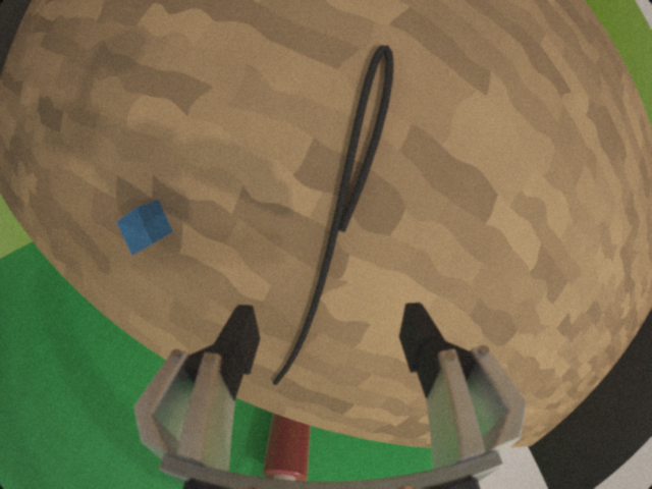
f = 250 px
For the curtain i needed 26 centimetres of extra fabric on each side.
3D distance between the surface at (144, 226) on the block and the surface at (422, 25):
26.5 centimetres.
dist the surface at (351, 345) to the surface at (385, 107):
20.8 centimetres.
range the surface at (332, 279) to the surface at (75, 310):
67.1 centimetres.
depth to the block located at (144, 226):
15.8 centimetres.
